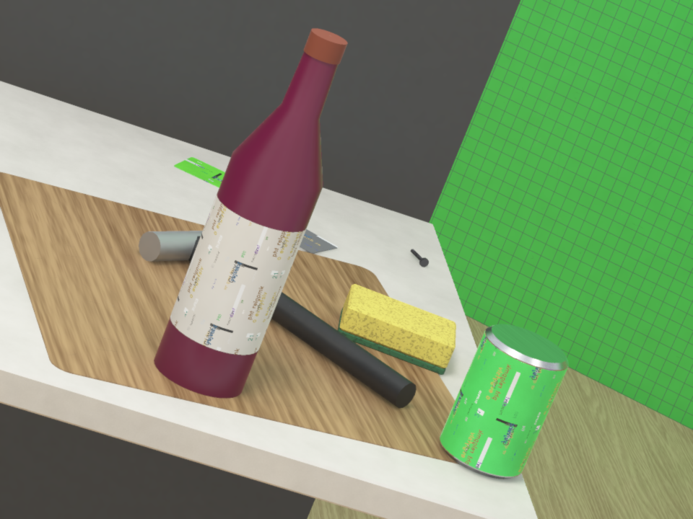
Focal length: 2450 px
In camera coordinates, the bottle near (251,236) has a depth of 191 centimetres.
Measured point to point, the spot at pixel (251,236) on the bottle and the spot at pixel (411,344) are 32 centimetres apart.
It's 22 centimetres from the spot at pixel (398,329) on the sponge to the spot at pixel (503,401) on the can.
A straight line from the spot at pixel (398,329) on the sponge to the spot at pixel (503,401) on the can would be 22 centimetres long.
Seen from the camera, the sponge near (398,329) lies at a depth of 220 centimetres.
